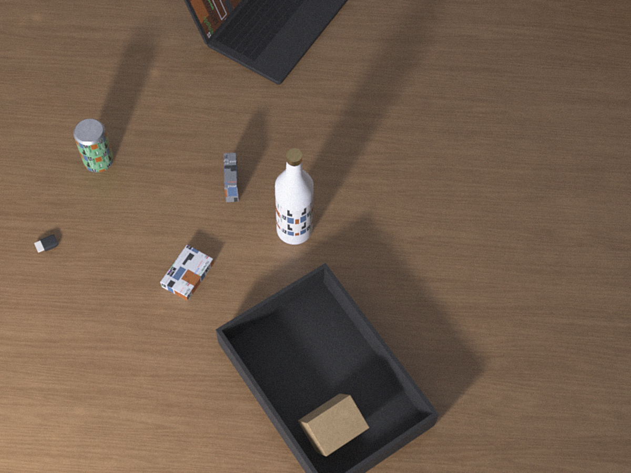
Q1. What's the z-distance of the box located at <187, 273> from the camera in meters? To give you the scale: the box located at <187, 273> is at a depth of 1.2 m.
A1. 1.2 m

